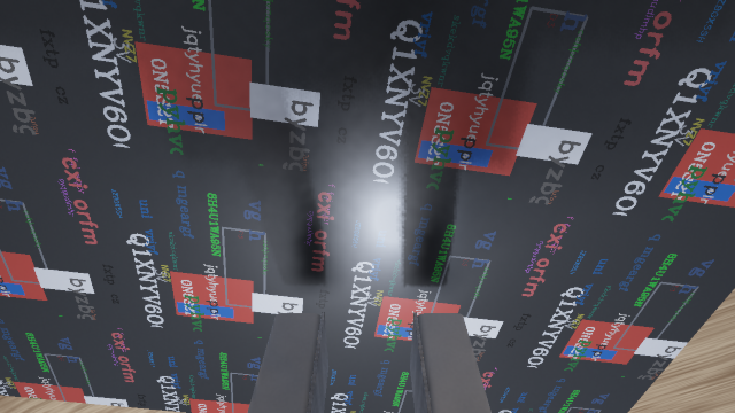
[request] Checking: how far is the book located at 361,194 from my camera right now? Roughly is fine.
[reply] Around 10 centimetres
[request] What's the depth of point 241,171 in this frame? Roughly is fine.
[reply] Around 9 centimetres
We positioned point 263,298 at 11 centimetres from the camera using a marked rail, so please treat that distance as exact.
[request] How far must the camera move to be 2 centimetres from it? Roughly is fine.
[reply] 9 centimetres
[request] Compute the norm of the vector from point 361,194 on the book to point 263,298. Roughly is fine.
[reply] Around 4 centimetres
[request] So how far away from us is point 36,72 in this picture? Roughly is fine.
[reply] Around 8 centimetres
